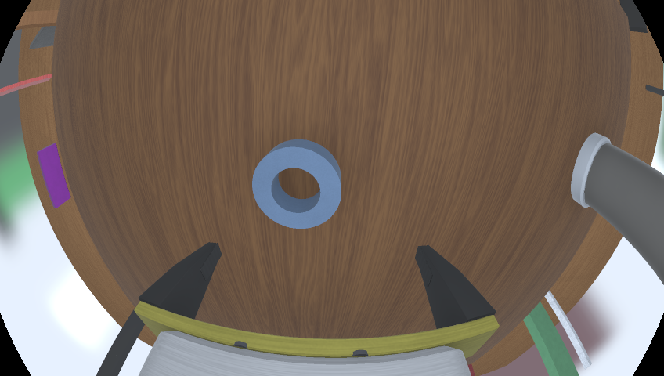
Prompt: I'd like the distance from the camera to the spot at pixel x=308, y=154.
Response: The camera is 127 mm from the spot at pixel x=308, y=154.

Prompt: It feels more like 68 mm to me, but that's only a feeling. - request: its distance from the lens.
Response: About 127 mm.

